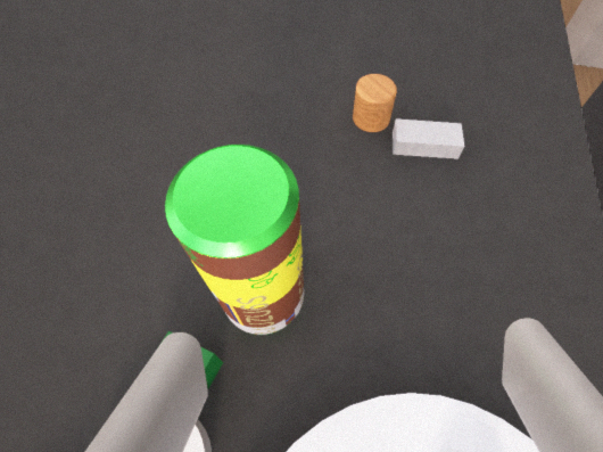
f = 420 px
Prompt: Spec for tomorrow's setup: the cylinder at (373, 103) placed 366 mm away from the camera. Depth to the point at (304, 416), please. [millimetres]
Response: About 255 mm.

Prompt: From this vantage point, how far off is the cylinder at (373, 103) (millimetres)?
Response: About 318 mm.

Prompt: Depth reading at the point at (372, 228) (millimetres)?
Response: About 309 mm.

